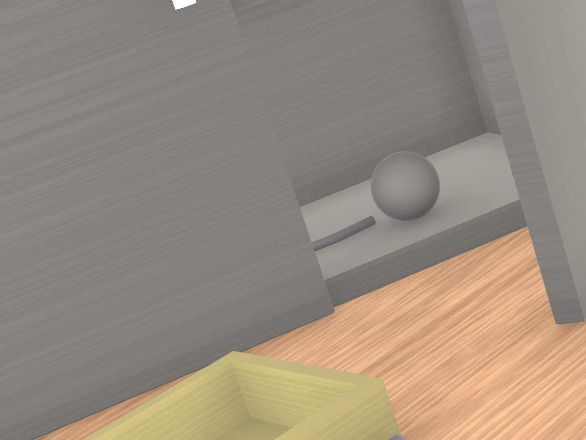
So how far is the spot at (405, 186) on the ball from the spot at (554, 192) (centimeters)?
About 18.4 centimetres apart.
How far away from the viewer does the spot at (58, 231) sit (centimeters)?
The camera is 62.9 centimetres from the spot at (58, 231).
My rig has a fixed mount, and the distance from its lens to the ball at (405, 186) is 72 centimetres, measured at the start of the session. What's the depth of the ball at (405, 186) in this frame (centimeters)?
No need to estimate: it's 72 centimetres.
